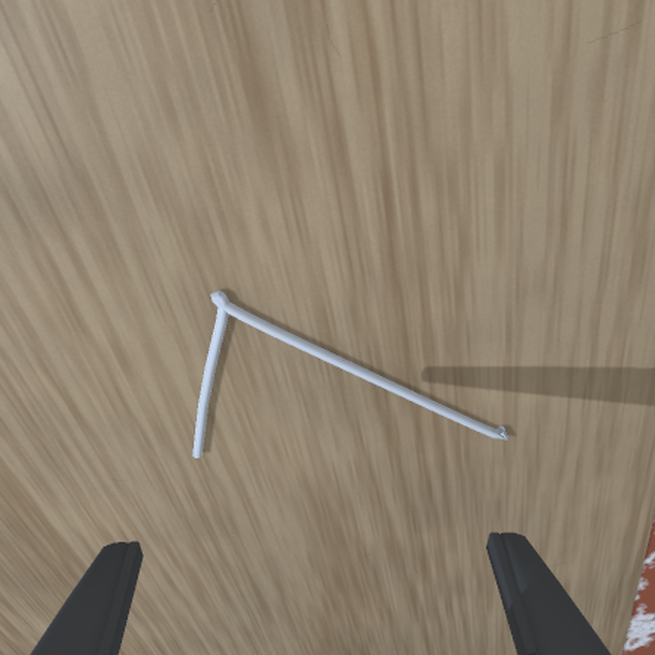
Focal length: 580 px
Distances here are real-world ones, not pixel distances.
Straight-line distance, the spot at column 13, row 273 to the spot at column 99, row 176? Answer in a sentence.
I'd say 4.3 centimeters.
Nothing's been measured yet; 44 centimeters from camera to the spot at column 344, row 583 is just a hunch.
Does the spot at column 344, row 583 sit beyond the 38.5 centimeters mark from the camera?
no
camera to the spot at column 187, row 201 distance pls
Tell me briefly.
About 16.5 centimeters.
